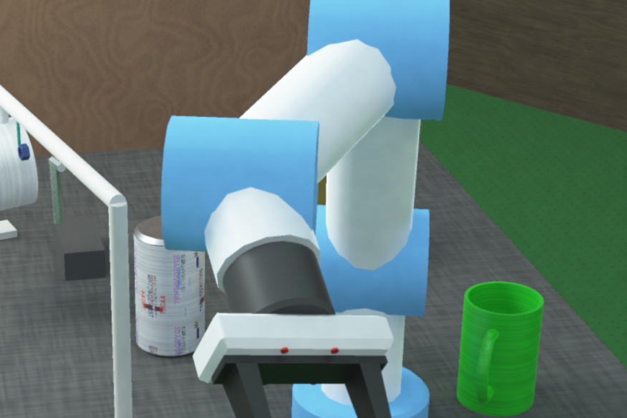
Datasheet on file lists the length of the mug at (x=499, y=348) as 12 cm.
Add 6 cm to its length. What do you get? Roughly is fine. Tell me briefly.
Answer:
That comes to 18 cm.
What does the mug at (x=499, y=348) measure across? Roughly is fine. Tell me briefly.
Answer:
7 cm
